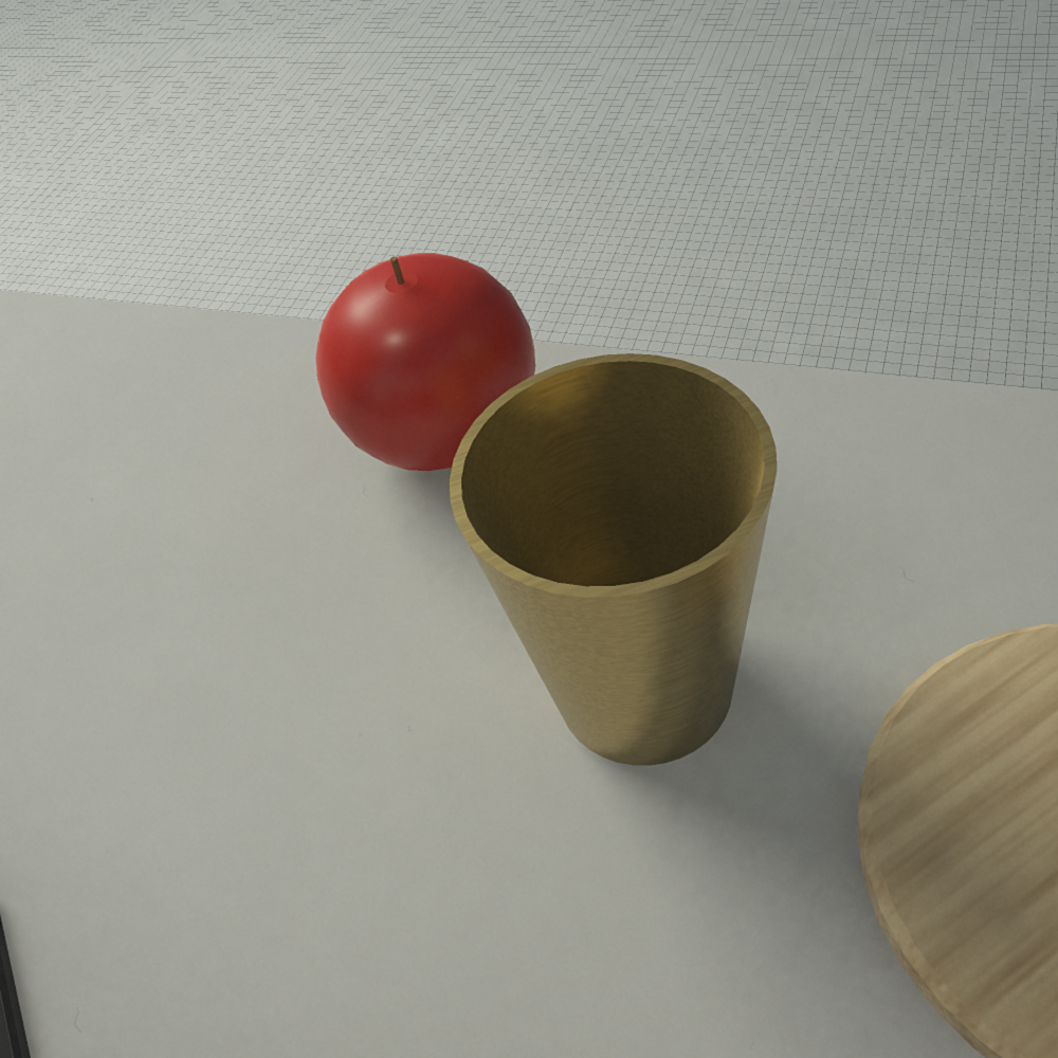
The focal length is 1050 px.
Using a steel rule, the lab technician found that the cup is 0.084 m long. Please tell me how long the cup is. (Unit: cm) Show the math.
Actual size ≈ 8.4 cm (as stated)
So the length is 8.4 cm.
